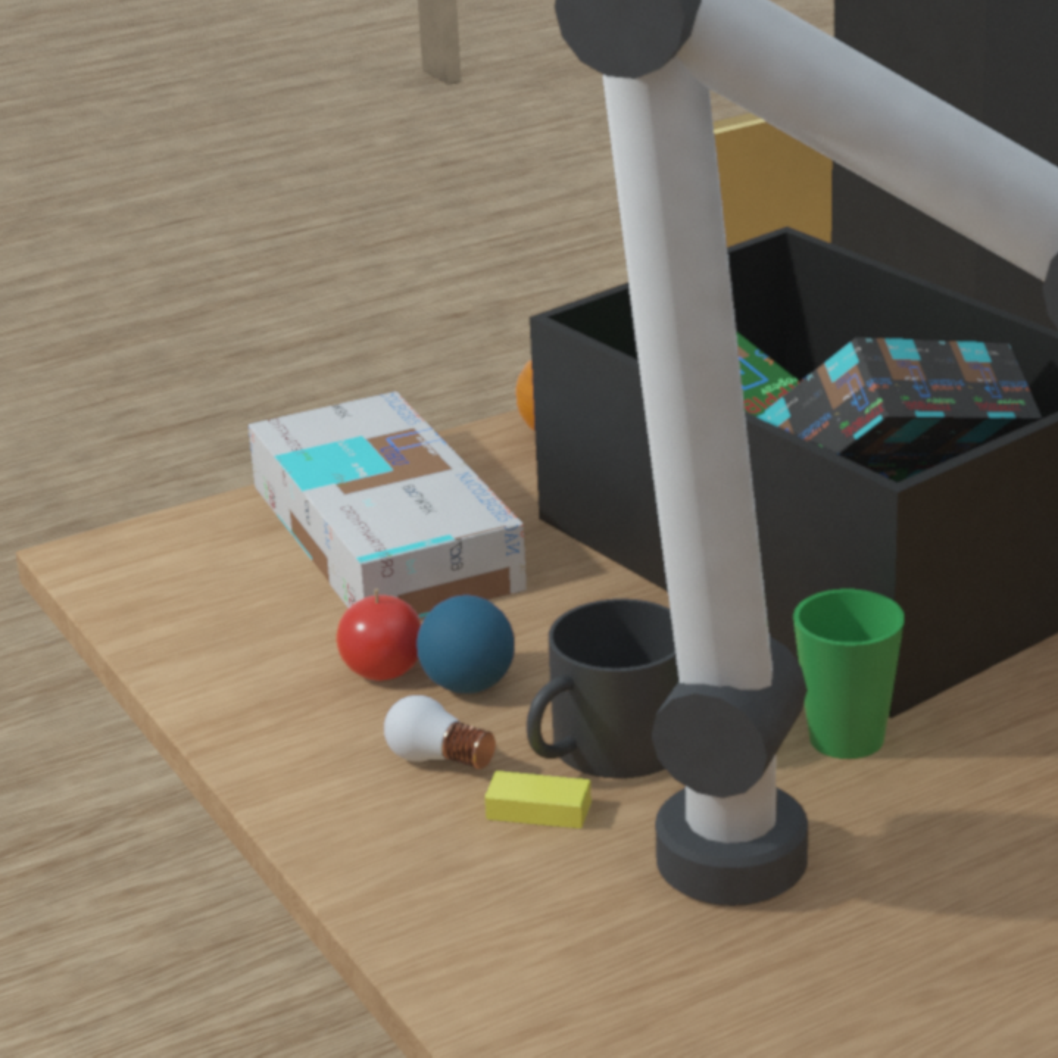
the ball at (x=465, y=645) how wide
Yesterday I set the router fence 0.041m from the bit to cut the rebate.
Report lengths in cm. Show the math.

Depth ≈ 168.8 cm
Edges: (418, 645), (514, 645)
Size in the image = 514 − 418 = 96 px
Focal length ≈ 2510 px
Actual size = depth × size in the image / focal length = 168.8 × 96 / 2510 = 6.5 cm
